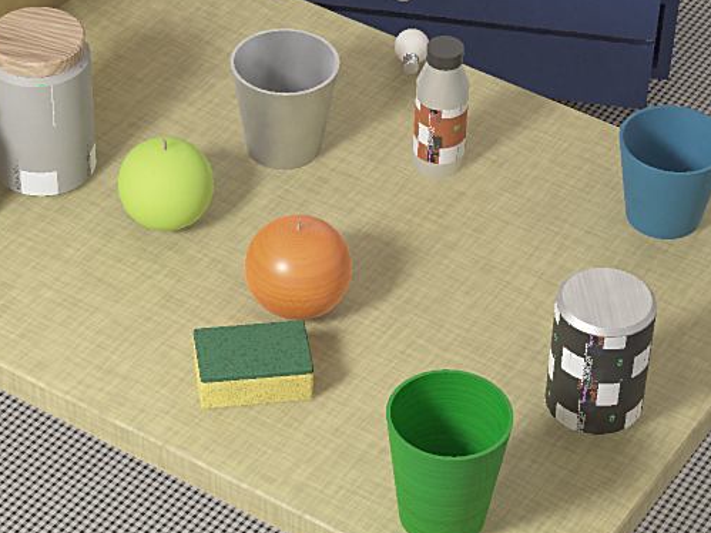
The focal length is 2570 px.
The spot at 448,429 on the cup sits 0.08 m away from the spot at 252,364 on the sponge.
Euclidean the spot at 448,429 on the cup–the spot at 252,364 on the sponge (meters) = 0.08
